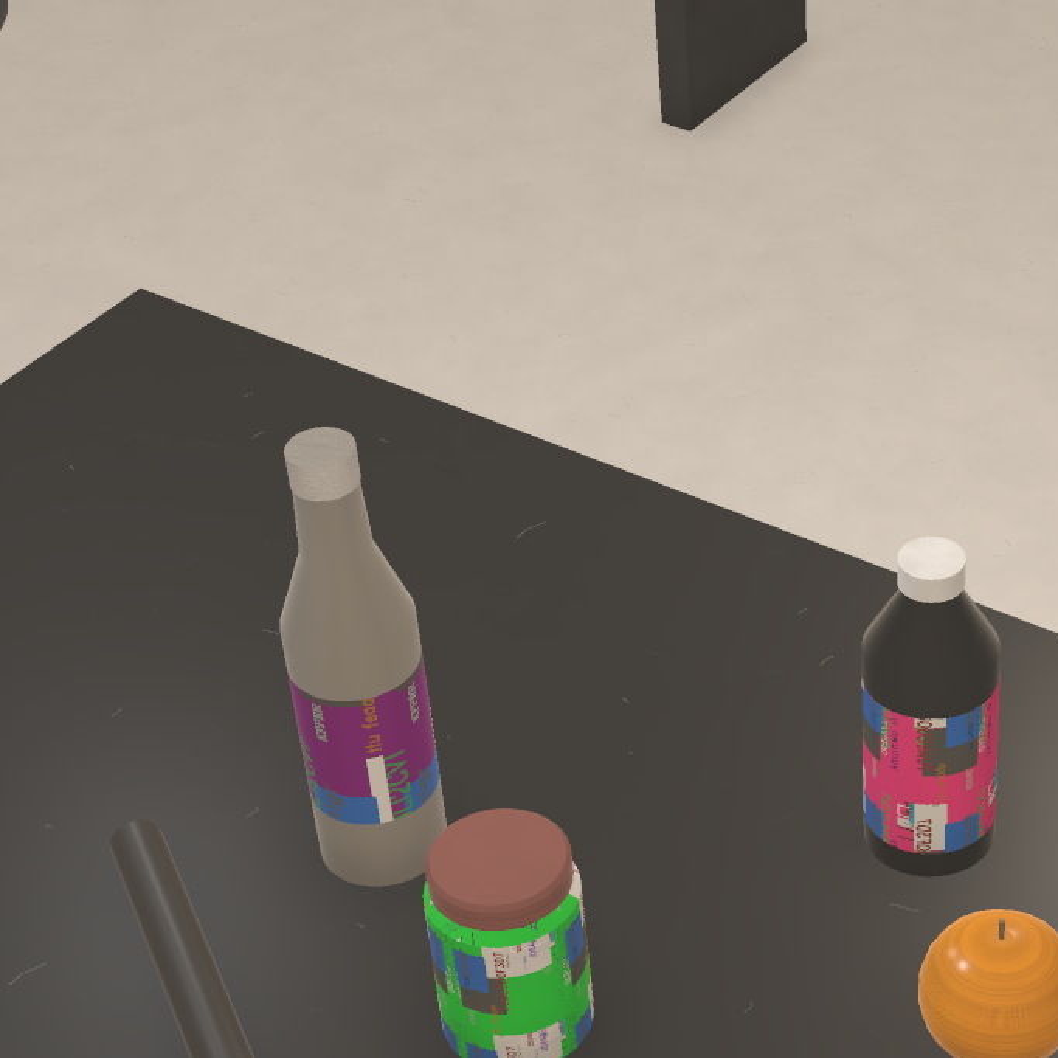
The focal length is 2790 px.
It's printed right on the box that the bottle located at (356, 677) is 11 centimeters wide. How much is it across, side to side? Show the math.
Actual span ≈ 11.0 cm (as stated)
There's nothing to calculate: the width is 11.0 cm.
